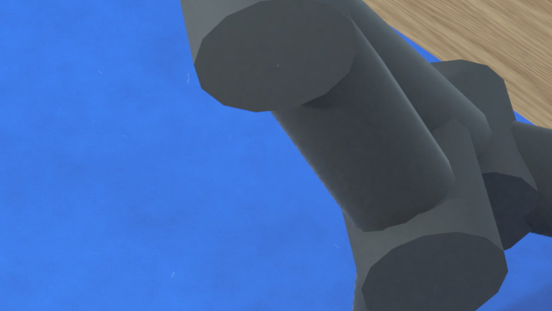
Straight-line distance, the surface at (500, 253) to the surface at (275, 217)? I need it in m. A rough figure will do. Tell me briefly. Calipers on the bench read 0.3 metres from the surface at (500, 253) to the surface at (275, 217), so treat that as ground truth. 0.3 metres, going by the figure you gave.
